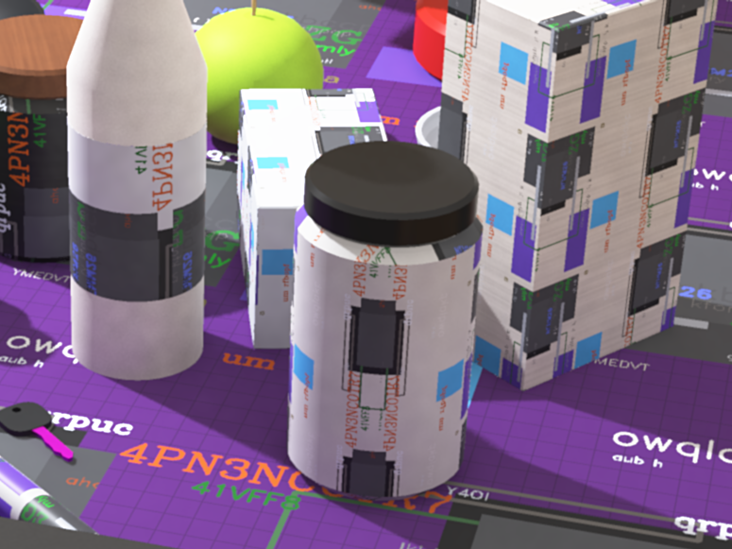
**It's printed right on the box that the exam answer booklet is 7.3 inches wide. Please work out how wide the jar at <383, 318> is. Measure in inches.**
~2.9 inches.

